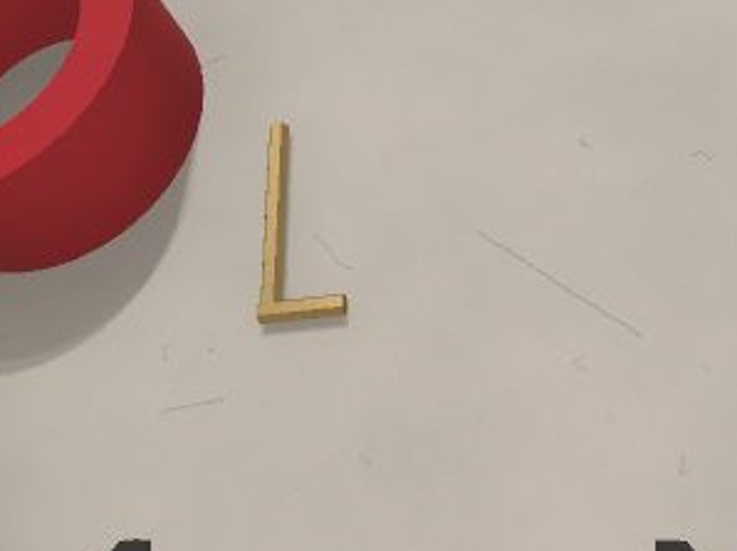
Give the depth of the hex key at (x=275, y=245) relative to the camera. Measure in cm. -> 26.6 centimetres.
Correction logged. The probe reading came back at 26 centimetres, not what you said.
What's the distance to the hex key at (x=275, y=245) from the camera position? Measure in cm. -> 26 centimetres.
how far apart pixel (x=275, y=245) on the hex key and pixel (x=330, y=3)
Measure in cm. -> 9.1 centimetres.
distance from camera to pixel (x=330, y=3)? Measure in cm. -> 29.8 centimetres.
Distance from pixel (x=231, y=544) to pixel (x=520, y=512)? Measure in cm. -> 7.4 centimetres.
